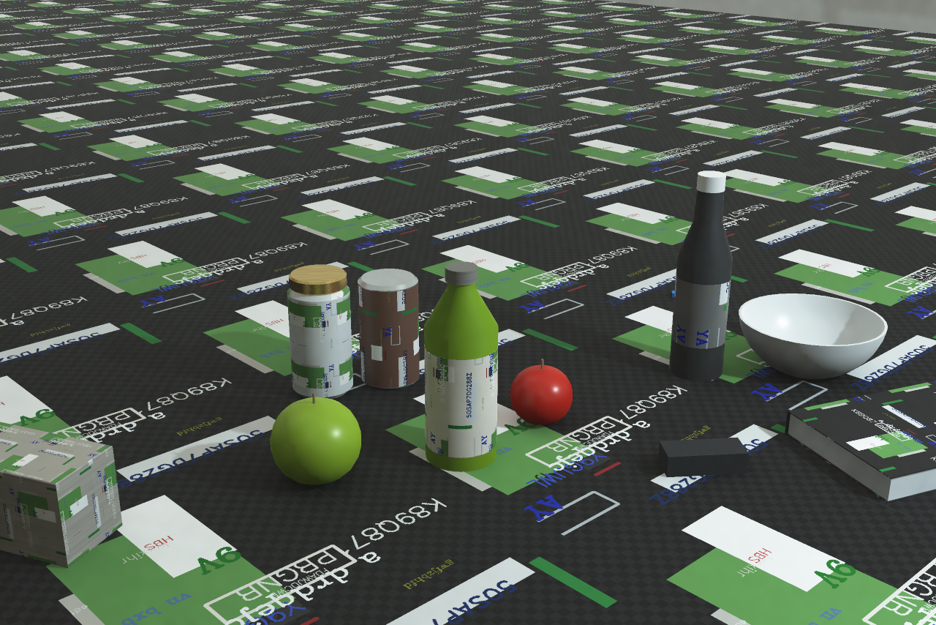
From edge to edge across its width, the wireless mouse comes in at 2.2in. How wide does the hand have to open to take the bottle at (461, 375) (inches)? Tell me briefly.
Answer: About 2.7in.
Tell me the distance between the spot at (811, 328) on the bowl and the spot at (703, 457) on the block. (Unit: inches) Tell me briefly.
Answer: About 14.5in apart.
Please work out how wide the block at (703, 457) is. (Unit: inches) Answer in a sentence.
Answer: I'd put it at 1.4in.
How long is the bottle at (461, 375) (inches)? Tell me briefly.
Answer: Estimated 7.9in.
